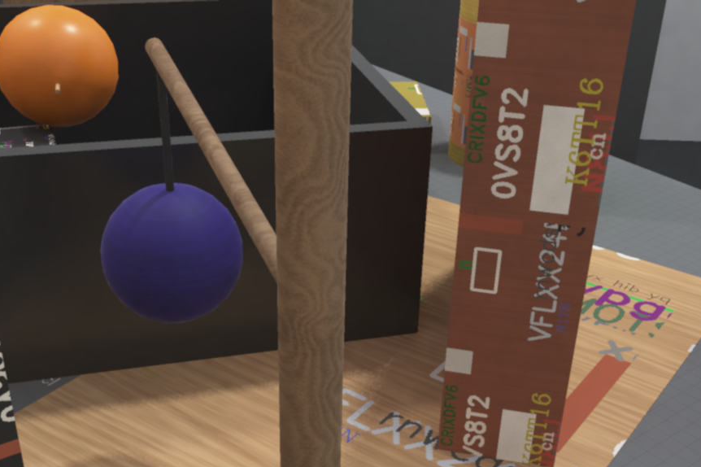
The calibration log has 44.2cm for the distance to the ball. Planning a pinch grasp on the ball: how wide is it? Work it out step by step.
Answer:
Distance = 44.2 cm (from the question)
Opposite edges: (101, 253), (242, 253)
Apparent size = 242 - 101 = 141 px
Focal length: about 920 px
Physical size = distance * apparent size / focal length = 44.2 * 141 / 920 = 6.8 cm
